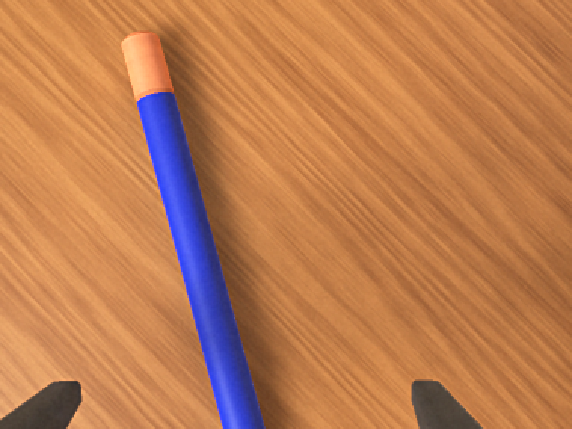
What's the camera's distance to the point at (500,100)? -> 161 mm
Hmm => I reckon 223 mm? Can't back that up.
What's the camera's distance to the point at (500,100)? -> 161 mm
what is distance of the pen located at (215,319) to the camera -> 145 mm
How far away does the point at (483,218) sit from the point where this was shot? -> 157 mm
